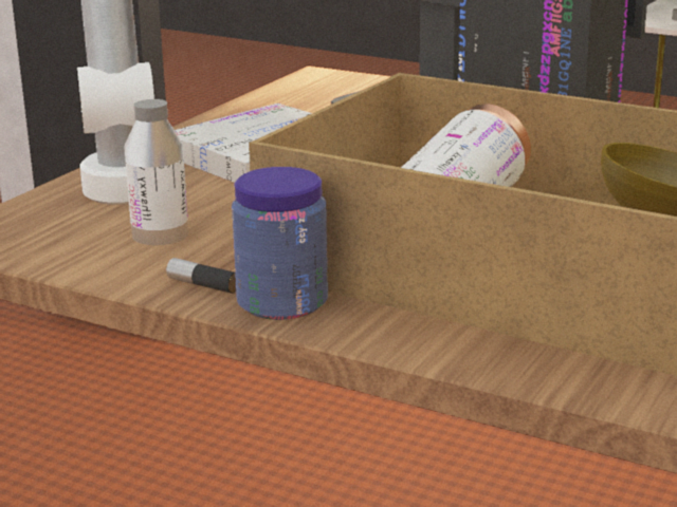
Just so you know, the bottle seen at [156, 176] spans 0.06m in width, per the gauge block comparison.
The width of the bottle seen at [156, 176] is 0.06m.
